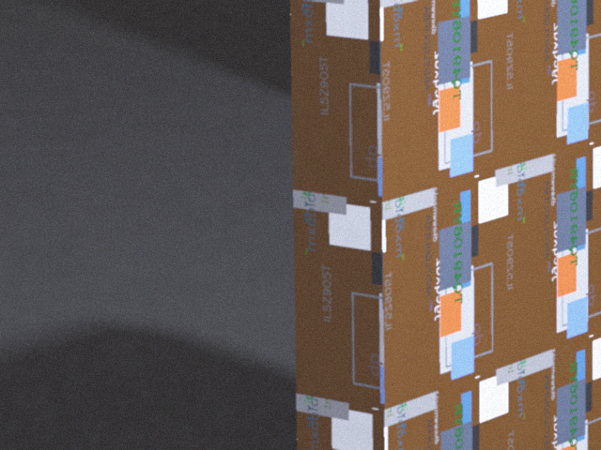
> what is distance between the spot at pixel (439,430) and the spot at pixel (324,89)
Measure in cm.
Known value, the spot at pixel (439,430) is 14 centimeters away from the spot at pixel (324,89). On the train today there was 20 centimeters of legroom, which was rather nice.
14 centimeters
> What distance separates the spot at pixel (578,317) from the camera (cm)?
about 141 centimeters
